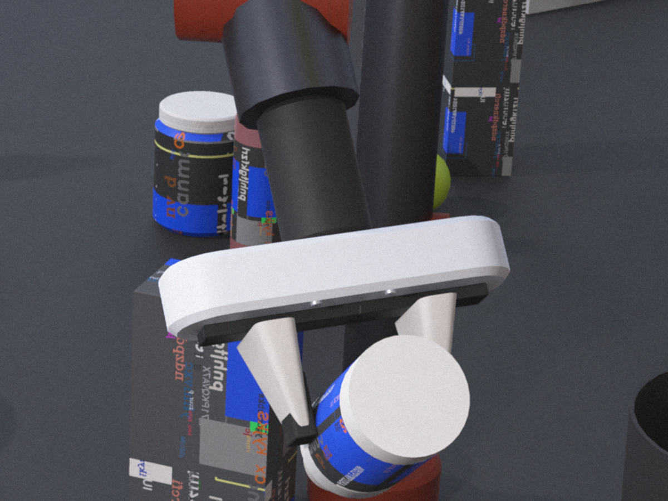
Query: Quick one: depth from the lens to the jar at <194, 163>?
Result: Its depth is about 200.2 centimeters.
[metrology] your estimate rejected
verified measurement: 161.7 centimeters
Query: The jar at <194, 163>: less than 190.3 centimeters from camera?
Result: Yes
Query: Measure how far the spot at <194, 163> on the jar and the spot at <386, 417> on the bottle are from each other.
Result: Straight line: 90.5 centimeters.
